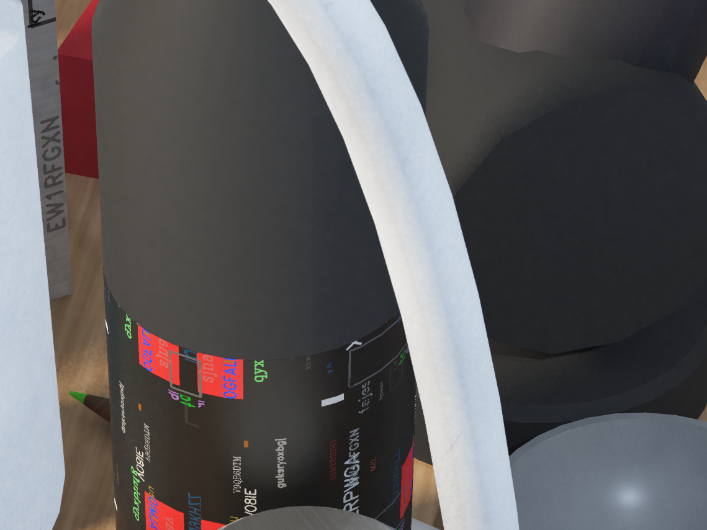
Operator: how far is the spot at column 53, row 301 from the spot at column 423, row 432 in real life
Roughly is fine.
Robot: 0.16 meters.
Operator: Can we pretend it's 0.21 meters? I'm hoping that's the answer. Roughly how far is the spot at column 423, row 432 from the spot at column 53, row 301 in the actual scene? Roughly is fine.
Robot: 0.16 meters.
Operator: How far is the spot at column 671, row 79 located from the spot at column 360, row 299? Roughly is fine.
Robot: 0.17 meters.
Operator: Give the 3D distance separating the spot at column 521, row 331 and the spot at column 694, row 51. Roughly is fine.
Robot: 0.1 meters.
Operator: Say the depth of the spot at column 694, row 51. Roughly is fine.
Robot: 0.9 meters.
